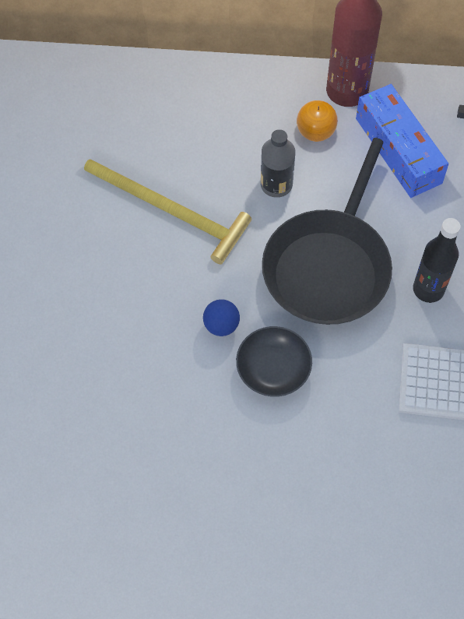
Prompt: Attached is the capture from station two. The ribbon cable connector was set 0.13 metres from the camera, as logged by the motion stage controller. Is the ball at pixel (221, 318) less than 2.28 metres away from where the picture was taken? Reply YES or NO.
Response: YES

